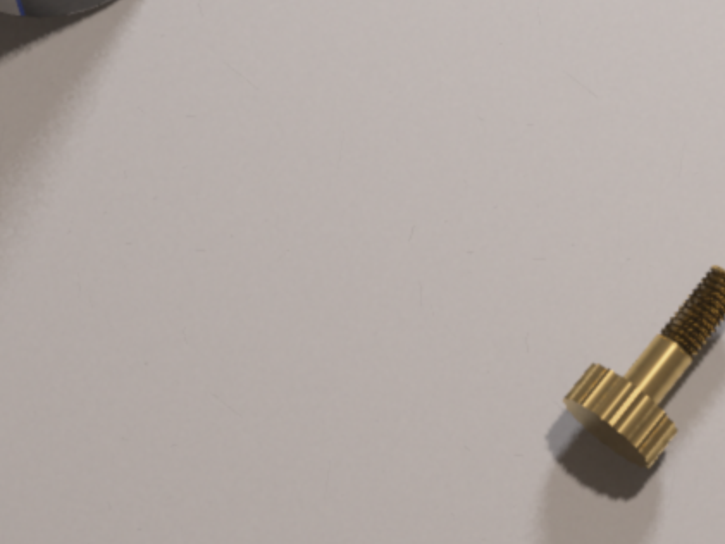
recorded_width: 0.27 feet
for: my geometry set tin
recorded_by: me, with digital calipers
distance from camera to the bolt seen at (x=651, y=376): 5.8 feet
